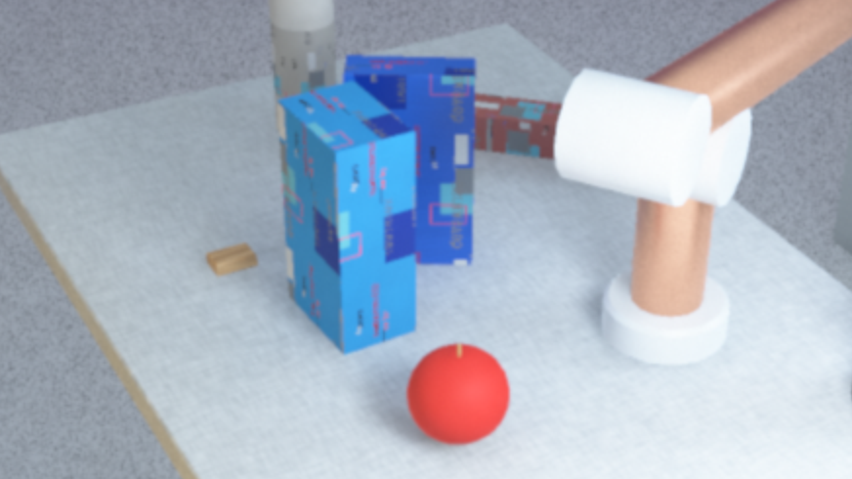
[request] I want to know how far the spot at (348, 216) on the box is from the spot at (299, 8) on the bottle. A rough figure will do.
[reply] 0.4 m.
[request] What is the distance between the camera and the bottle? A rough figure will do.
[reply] 1.5 m.
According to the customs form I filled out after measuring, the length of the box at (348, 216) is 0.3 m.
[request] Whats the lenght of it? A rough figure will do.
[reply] 0.3 m.
